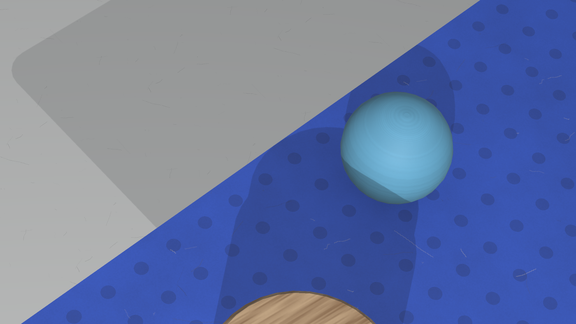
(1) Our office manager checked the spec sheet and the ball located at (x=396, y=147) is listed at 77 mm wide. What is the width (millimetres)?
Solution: 77
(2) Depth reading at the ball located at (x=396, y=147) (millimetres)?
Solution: 905
